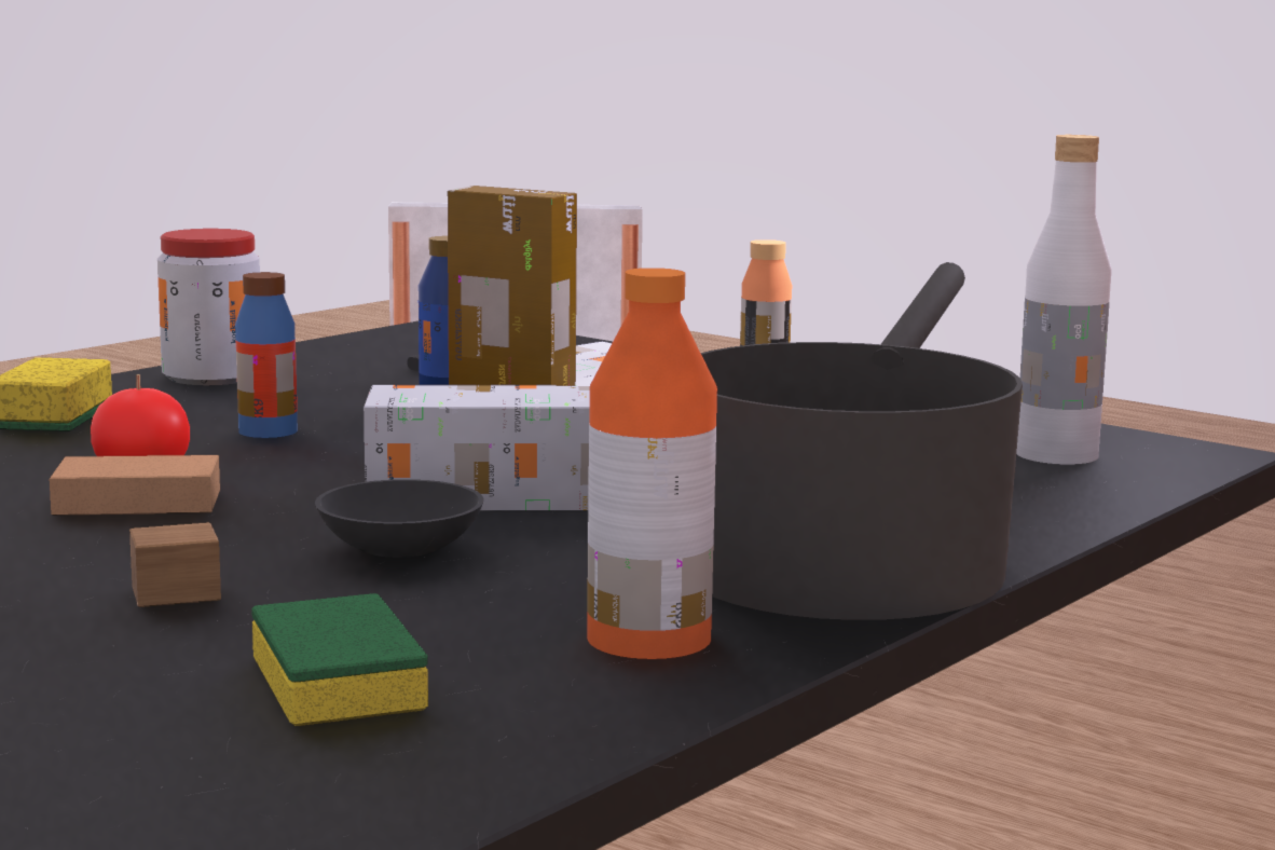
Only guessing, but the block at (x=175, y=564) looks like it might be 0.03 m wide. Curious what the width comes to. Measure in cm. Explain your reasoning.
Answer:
Depth ≈ 103.9 cm
Opposite edges: (131, 568), (219, 561)
Size in the image = sqrt((219 - 131)^2 + (568 - 561)^2) = 88 px
Focal length ≈ 1940 px
True size = depth * size in the image / focal length = 103.9 * 88 / 1940 = 4.7 cm
